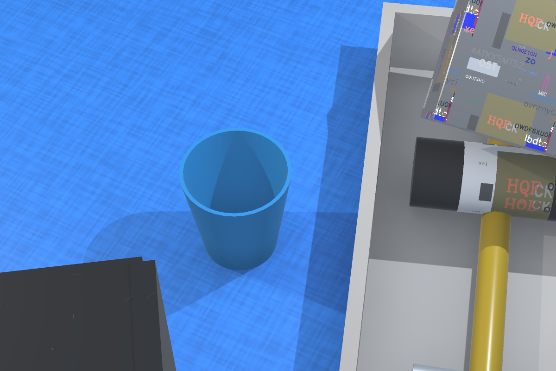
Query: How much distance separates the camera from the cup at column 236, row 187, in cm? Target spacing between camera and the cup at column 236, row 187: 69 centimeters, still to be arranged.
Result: 92.6 centimeters.
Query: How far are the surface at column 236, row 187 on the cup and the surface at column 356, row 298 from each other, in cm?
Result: 17.1 centimeters.
